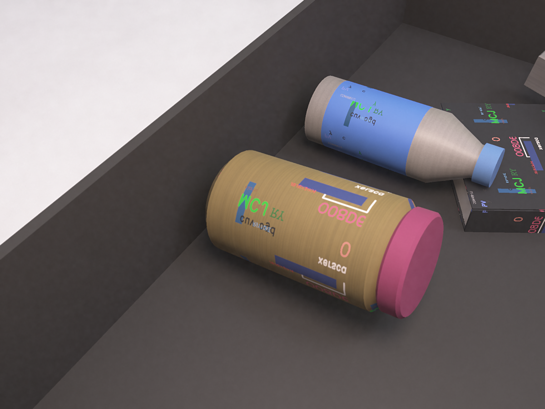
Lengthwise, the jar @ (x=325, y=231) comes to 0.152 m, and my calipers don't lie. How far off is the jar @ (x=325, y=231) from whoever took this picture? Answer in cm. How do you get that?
Physical size ≈ 15.2 cm (as stated)
Endpoints: (207, 198), (434, 269)
Size in the image = √((434 - 207)² + (269 - 198)²) = 238 px
Focal length ≈ 600 px
Depth = focal length · physical size / size in the image = 600 · 15.2 / 238 = 38.3 cm
